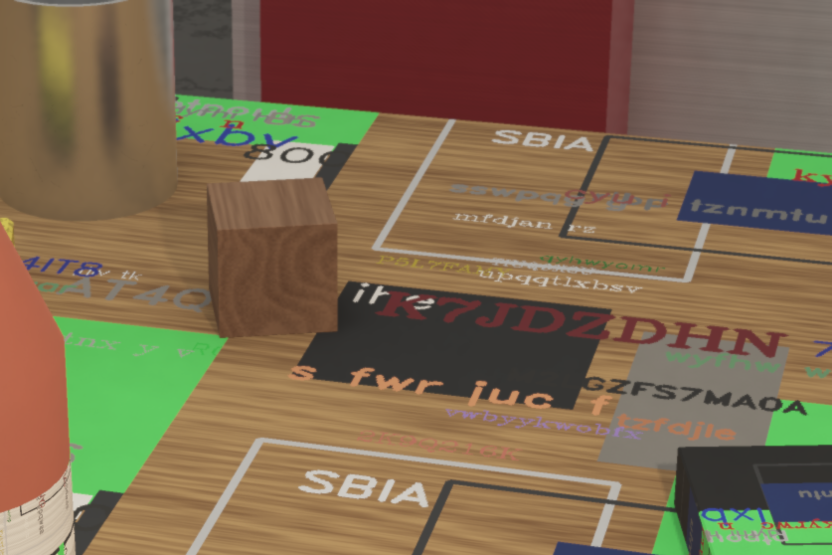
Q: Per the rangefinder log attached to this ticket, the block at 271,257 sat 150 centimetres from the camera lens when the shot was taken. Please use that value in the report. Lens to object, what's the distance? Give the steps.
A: Depth ≈ 150.0 cm (from the question)
So the depth is 150.0 cm.
